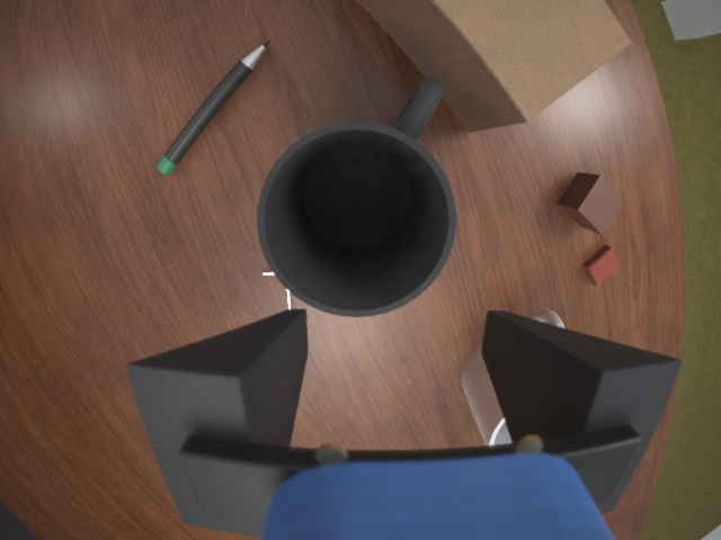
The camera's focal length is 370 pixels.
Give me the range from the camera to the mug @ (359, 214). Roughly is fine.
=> 9 inches
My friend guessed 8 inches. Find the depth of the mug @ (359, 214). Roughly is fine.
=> 9 inches
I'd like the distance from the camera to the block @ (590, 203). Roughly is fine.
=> 8 inches
